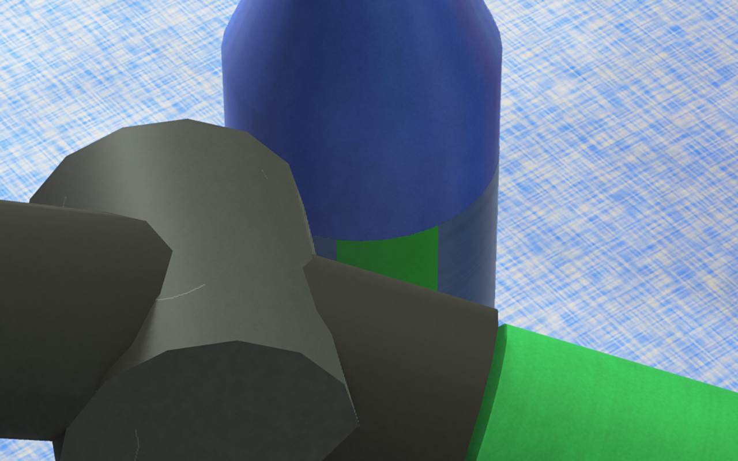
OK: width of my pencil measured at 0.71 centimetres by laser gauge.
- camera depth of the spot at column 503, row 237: 110.8 centimetres
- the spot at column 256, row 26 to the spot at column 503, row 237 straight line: 25.4 centimetres
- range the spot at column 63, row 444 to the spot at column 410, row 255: 16.9 centimetres
